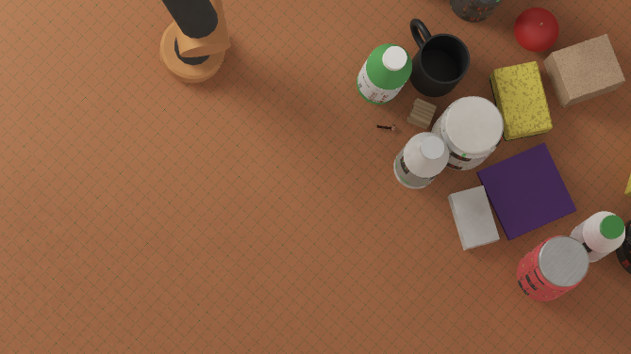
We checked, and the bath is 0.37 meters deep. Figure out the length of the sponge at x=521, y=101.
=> 0.1 meters
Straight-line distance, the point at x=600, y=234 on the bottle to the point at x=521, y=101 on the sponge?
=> 0.23 meters
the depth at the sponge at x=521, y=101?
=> 3.51 meters
